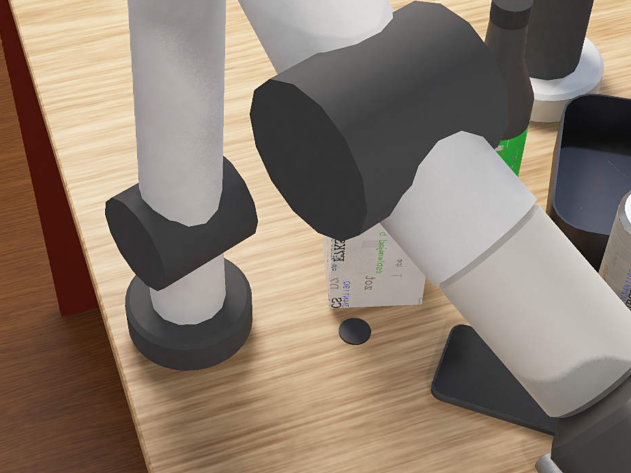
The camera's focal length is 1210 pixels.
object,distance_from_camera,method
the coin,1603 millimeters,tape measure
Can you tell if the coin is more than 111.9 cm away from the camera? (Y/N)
Y
